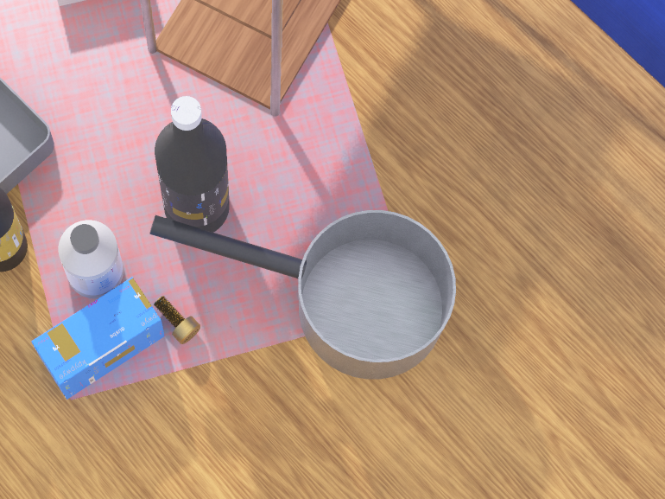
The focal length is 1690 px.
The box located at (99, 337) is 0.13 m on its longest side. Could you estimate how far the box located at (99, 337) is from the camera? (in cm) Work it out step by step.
Physical span: about 13.0 cm (your figure)
Opposite edges: (48, 370), (150, 305)
Span in the image = sqrt((150 - 48)^2 + (370 - 305)^2) = 121 px
Depth = focal length * physical span / span in the image = 1690 * 13.0 / 121 = 181.6 cm
